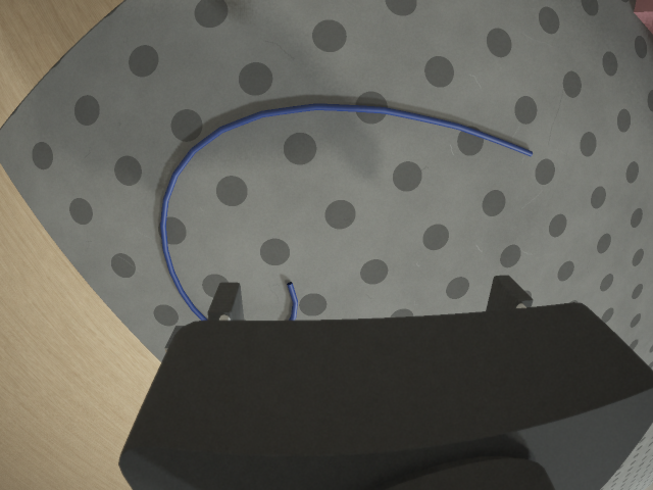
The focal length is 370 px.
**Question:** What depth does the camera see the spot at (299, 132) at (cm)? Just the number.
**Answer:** 17.7

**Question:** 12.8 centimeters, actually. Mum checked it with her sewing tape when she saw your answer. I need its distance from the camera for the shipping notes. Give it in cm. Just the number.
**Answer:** 12.8

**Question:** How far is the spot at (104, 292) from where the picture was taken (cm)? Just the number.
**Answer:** 14.7

